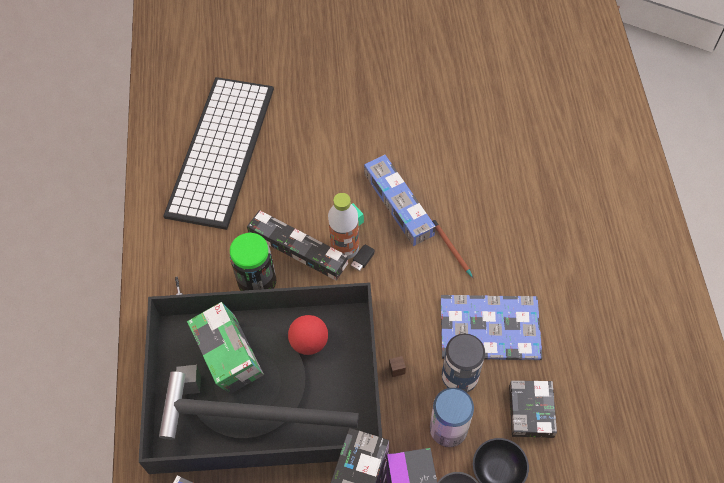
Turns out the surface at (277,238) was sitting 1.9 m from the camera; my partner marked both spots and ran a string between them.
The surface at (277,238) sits 1.9 m from the camera.
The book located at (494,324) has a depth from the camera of 1.82 m.
